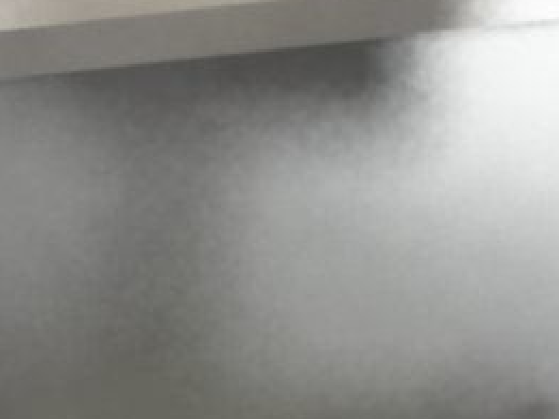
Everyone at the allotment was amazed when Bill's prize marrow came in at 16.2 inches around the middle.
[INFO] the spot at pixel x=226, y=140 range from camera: 5.3 inches
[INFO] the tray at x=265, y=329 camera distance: 5.6 inches
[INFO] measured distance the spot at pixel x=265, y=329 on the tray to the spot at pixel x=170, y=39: 2.7 inches
